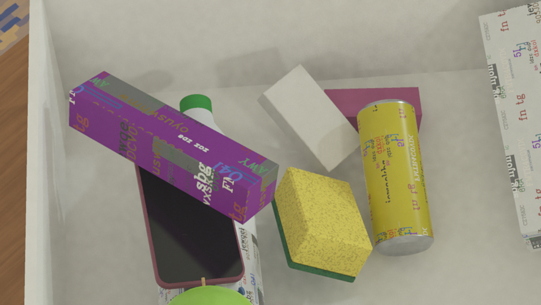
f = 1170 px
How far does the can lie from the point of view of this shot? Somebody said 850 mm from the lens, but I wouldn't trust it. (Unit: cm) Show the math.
Real size ≈ 14.0 cm
Endpoints: (382, 100), (406, 255)
Size in the image = √((406 − 382)² + (255 − 100)²) = 157 px
Depth = focal length × real size ÷ size in the image = 1170 × 14.0 ÷ 157 = 104.3 cm
